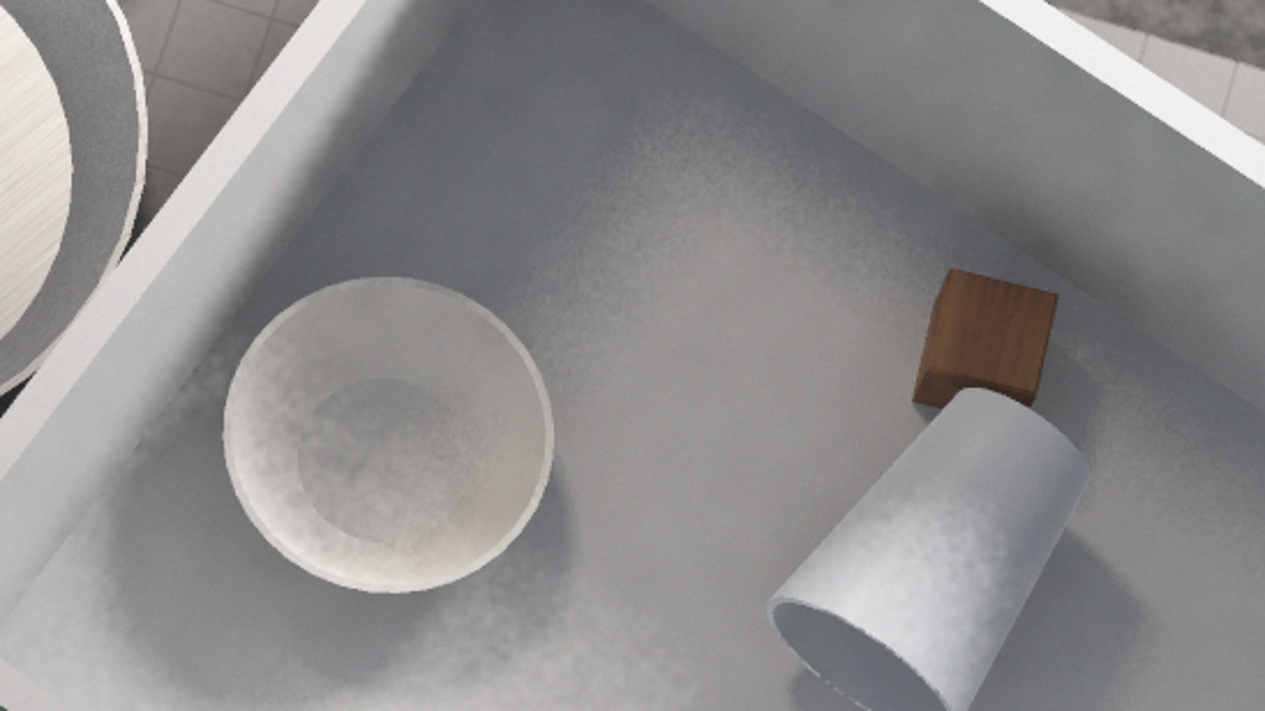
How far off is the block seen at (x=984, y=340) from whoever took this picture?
1.87 m
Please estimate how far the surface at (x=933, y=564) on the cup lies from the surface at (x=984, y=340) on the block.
0.1 m
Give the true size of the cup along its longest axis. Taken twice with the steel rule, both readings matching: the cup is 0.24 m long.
0.24 m
